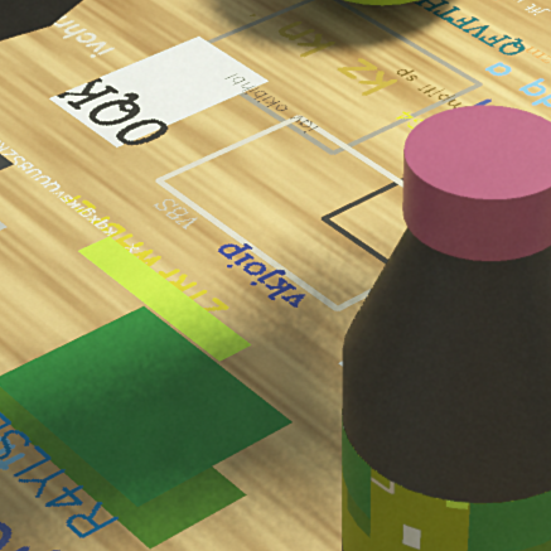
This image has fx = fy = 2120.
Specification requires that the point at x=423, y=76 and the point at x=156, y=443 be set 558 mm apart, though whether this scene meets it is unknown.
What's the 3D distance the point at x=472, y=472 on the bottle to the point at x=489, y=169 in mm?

56 mm

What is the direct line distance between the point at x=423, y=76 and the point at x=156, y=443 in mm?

192 mm

